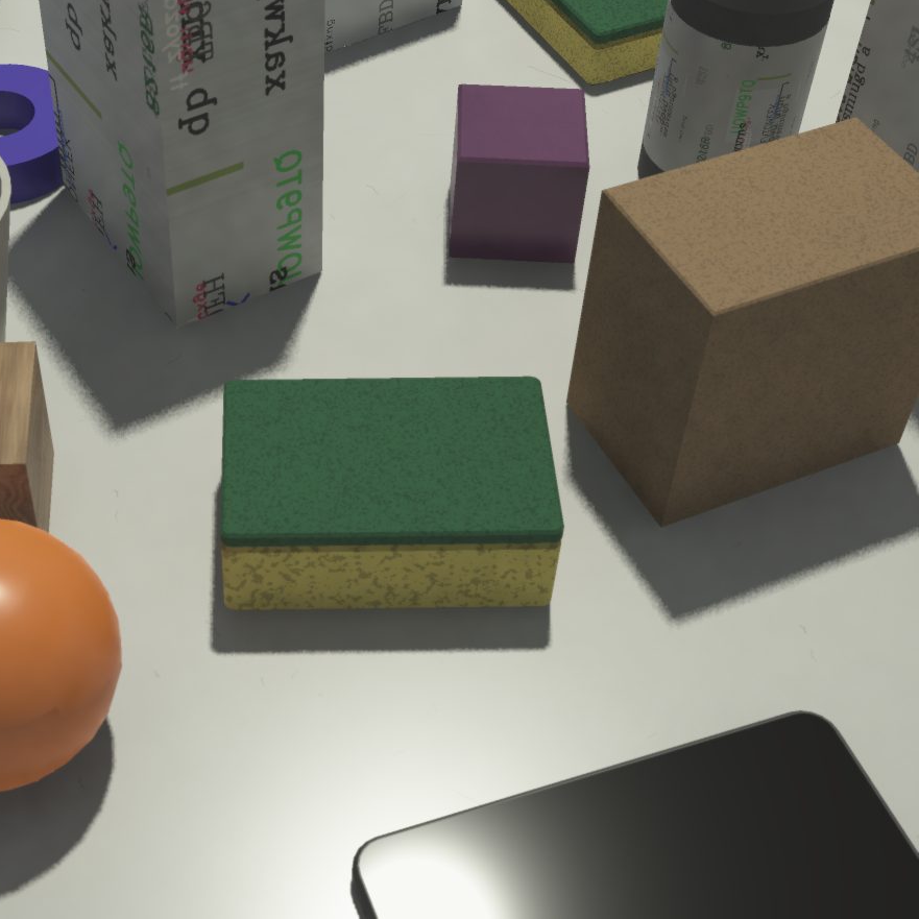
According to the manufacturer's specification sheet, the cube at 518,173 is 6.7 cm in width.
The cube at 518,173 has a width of 6.7 cm.
